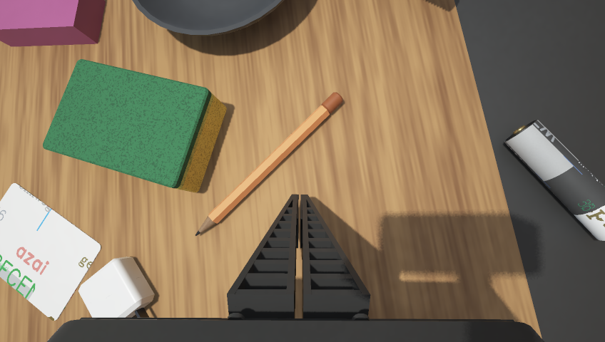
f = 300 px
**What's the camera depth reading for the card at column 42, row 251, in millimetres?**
197mm, roughly.

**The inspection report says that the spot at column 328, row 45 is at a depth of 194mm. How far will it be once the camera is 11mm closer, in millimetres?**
It works out to 183mm.

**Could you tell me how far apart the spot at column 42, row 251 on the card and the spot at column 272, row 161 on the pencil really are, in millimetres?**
164mm

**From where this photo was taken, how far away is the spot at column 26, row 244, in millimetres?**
The camera is 199mm from the spot at column 26, row 244.

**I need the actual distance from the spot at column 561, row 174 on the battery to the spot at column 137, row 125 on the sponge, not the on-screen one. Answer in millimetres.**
It comes to 225mm.

